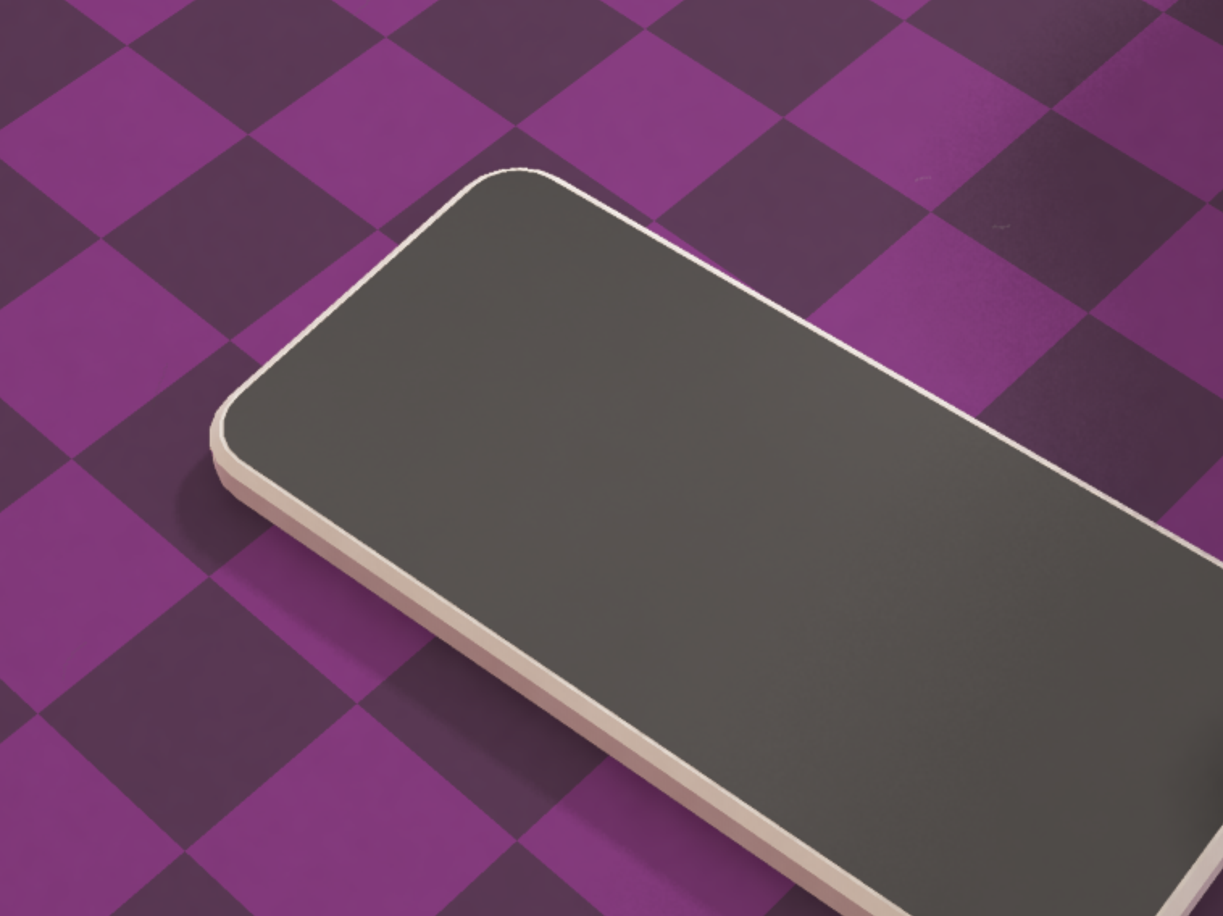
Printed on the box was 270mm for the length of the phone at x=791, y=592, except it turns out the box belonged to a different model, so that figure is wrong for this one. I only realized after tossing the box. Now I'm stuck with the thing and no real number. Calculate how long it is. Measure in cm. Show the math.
Depth ≈ 33.2 cm
Endpoints: (367, 276), (1222, 865)
Apparent span = √((1222 - 367)² + (865 - 276)²) = 1038 px
Focal length ≈ 2560 px
Physical span = depth × apparent span / focal length = 33.2 × 1038 / 2560 = 13.5 cm
